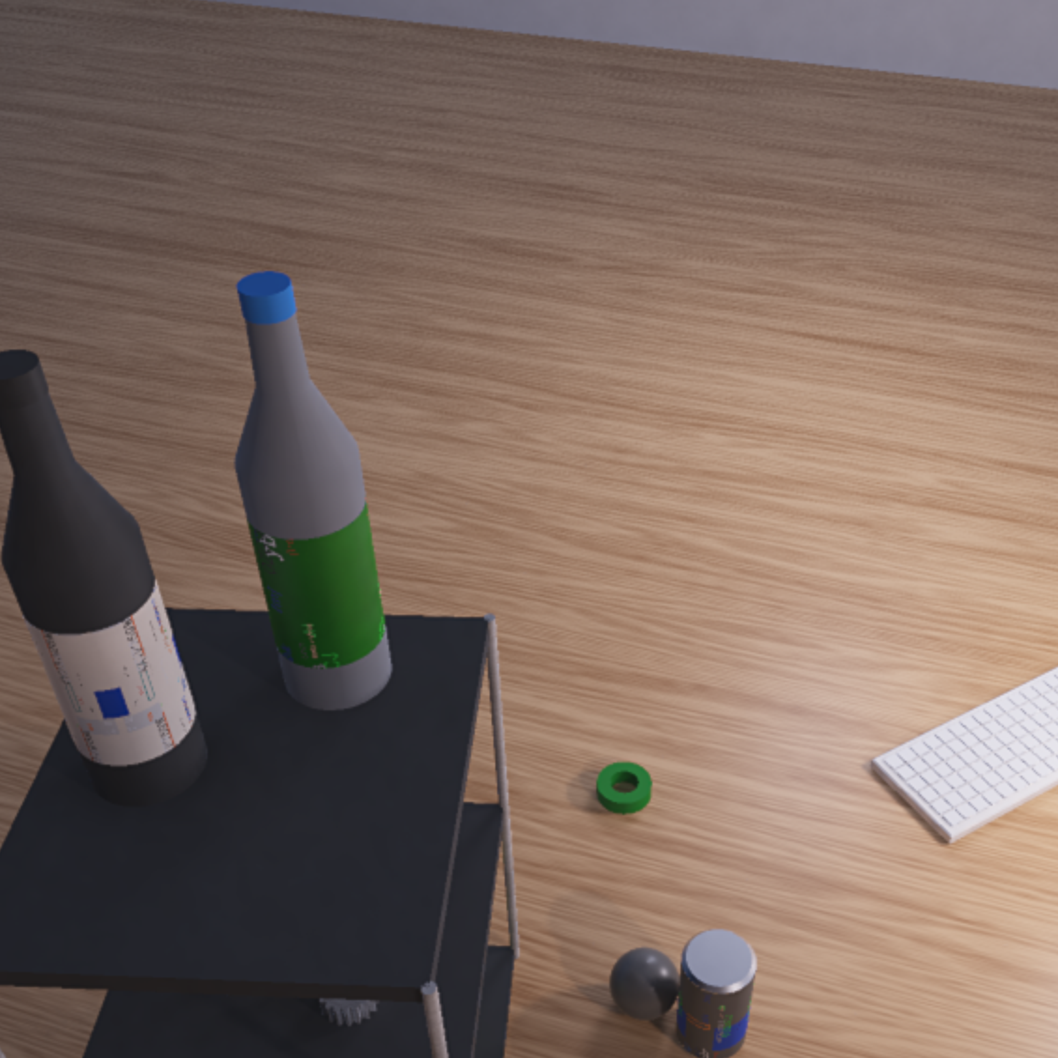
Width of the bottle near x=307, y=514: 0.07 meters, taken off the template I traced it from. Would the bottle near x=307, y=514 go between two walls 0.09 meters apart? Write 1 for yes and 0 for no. 1
